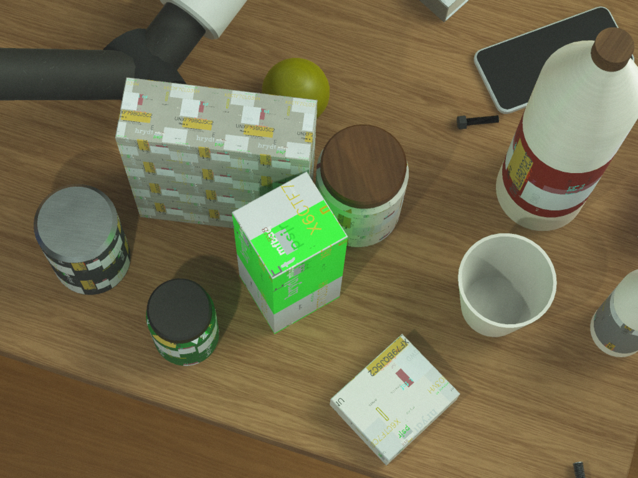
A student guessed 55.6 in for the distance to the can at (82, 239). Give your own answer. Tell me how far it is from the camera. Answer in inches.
About 45.4 in
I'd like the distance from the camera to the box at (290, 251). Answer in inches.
About 42.4 in
